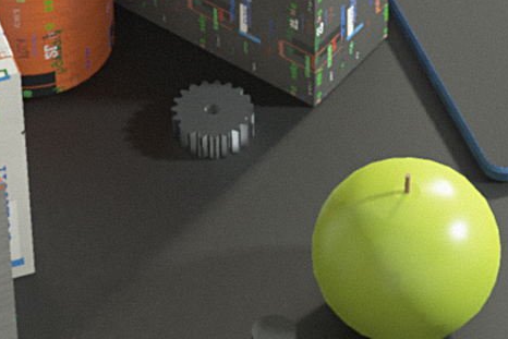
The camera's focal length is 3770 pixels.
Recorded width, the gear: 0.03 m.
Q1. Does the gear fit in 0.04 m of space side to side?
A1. Yes

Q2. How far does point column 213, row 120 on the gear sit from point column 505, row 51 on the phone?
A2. 0.12 m

